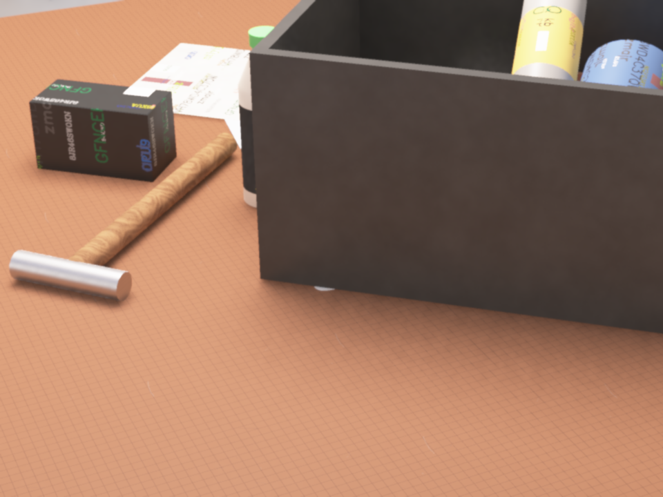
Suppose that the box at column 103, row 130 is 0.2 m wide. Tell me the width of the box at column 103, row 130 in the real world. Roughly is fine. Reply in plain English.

You said it's 0.2 m.

